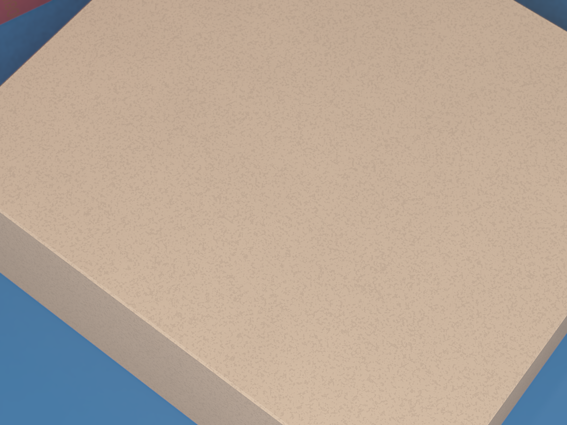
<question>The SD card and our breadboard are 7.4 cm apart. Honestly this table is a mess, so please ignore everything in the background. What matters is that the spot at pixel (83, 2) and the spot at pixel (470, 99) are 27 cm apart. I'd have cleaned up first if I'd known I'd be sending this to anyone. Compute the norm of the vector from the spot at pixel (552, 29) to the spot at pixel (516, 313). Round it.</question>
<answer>16 cm.</answer>
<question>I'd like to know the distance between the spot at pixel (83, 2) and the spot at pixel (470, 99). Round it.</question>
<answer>27 cm.</answer>
